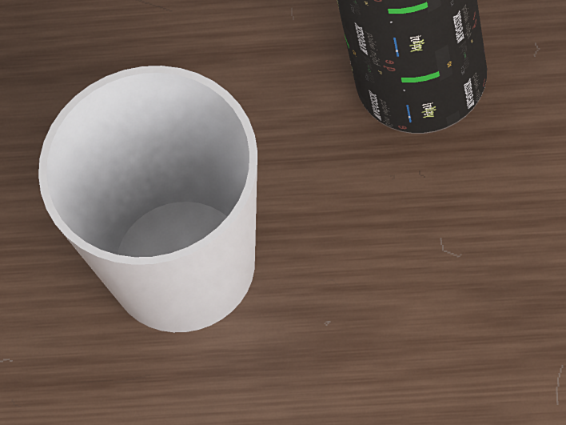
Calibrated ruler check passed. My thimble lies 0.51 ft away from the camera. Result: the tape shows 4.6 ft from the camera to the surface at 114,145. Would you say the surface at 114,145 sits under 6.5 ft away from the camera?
Yes.
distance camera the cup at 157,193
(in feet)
Roughly 4.7 ft.
